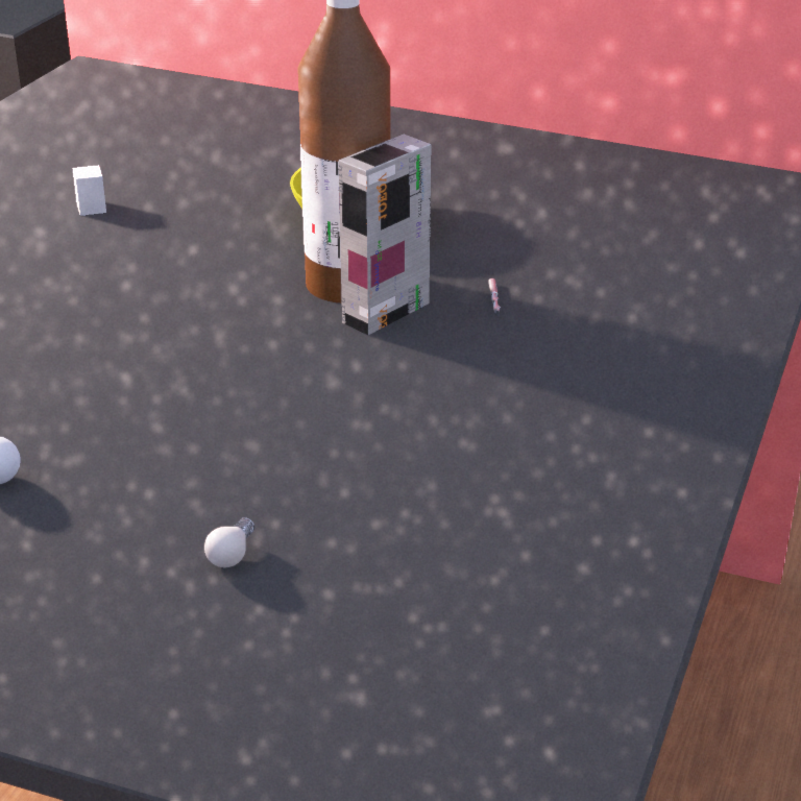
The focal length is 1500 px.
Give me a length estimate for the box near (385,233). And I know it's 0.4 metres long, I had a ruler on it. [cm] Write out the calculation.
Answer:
Real span = 40.0 cm (from the question)
So the length is 40.0 cm.
